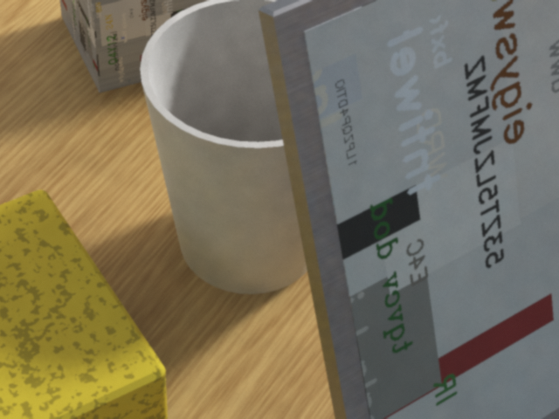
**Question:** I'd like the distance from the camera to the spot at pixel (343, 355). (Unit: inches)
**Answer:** 17.8 inches.

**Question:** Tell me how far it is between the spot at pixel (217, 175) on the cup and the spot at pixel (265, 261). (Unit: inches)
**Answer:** 2.4 inches.

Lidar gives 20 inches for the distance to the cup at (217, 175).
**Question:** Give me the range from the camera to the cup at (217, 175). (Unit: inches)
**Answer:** 20 inches.

